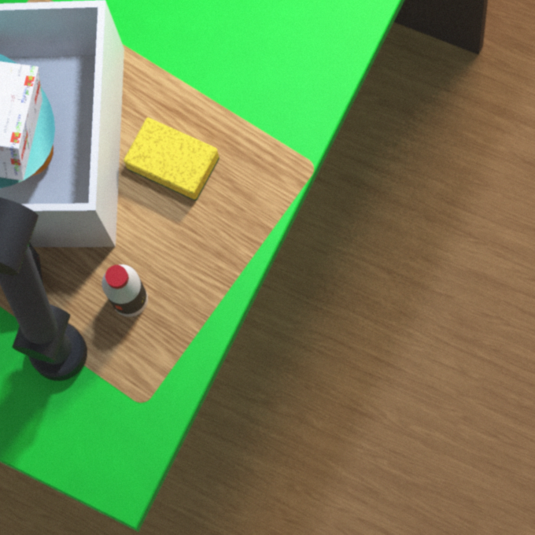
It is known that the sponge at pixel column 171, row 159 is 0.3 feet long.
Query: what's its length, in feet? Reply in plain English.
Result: 0.3 feet end to end.
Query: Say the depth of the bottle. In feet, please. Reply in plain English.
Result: 5.9 feet from the camera.
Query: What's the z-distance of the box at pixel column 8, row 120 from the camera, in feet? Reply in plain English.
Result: The depth is 5.9 feet.
